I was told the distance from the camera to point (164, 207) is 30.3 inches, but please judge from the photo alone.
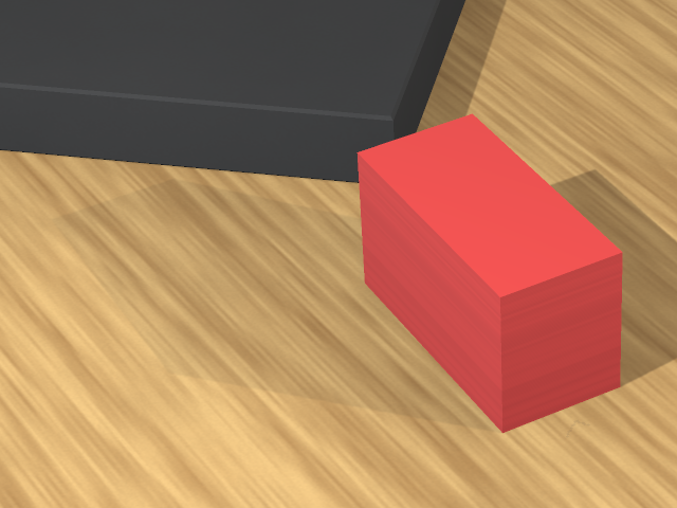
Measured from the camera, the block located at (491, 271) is 20.6 inches away.
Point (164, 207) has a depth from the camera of 24.2 inches.
